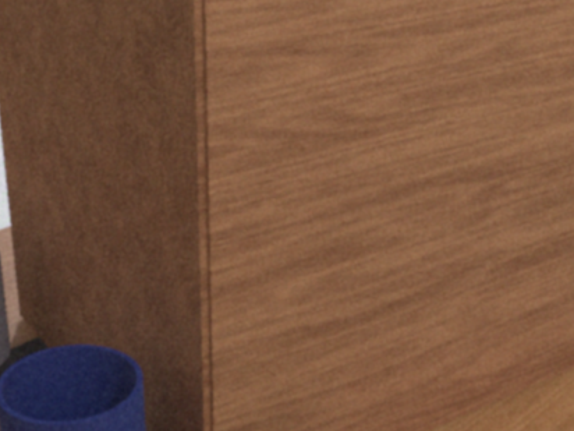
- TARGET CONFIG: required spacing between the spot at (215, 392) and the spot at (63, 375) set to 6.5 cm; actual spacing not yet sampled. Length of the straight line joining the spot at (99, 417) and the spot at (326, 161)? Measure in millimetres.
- About 176 mm, straight-line.
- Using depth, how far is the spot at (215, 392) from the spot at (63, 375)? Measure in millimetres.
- Roughly 89 mm in a straight line.
